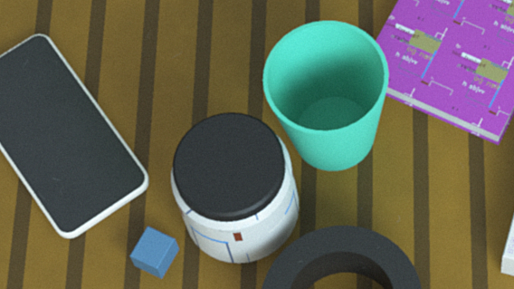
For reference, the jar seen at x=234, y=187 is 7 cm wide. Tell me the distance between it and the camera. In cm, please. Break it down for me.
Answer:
Physical size = 7.0 cm, as given
Opposite edges: (177, 202), (292, 173)
Size in pixels = sqrt((292 - 177)^2 + (202 - 173)^2) = 119 px
Focal length ≈ 1680 px
Distance from the camera = focal length * physical size / size in pixels = 1680 * 7.0 / 119 = 98.8 cm
